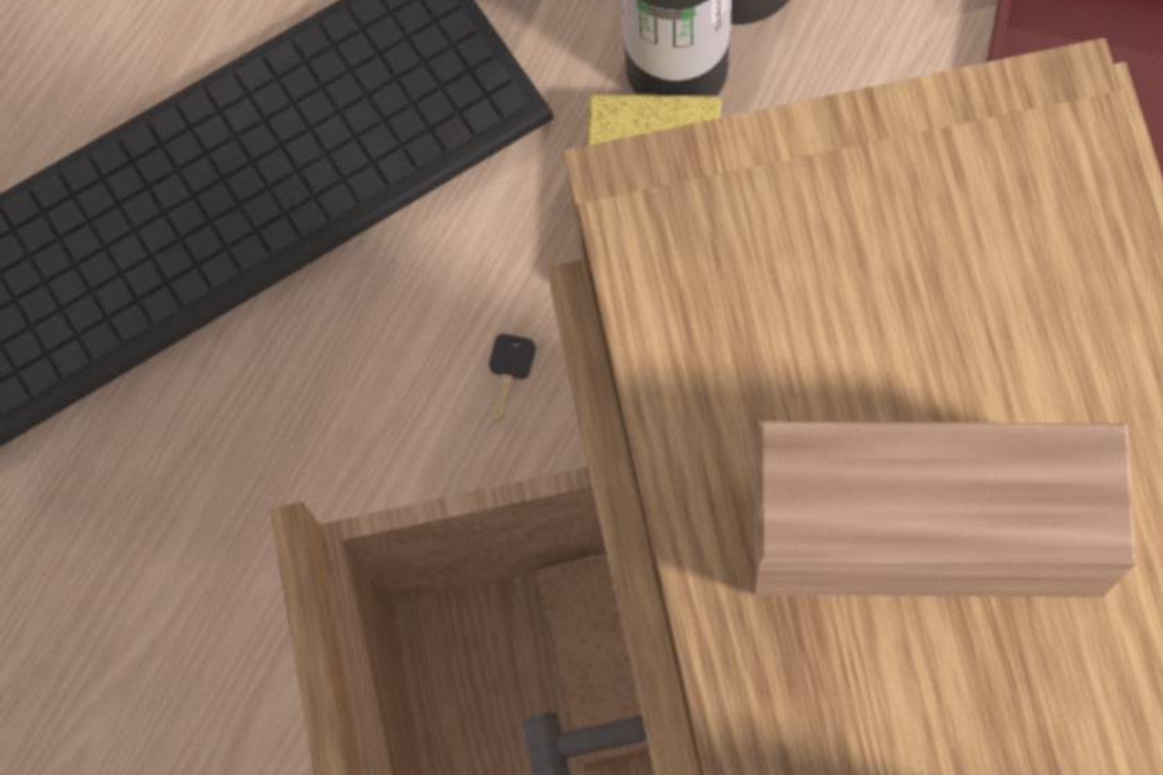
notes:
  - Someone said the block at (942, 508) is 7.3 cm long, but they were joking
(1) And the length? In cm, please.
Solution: 8.8
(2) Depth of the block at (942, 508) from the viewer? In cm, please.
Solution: 43.1
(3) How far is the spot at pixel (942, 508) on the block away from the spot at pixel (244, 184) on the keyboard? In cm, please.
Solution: 70
